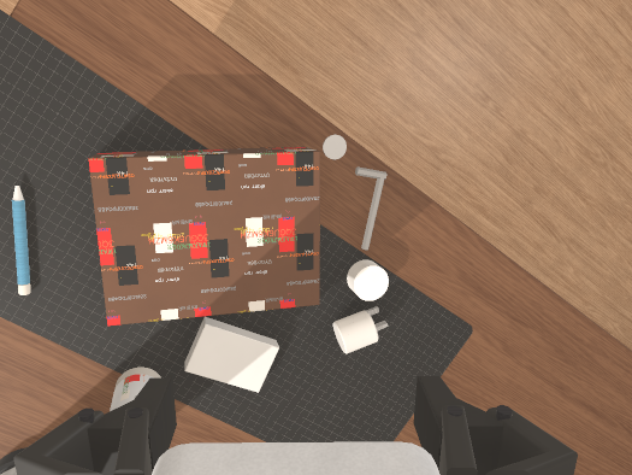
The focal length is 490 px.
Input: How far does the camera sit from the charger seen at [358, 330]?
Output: About 54.3 cm
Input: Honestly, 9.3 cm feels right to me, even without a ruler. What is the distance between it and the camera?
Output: About 54.3 cm
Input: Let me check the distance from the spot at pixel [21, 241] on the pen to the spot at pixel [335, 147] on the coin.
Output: About 32.1 cm
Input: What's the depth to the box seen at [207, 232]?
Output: About 44.6 cm
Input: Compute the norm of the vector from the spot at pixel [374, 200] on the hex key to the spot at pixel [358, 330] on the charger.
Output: About 14.3 cm
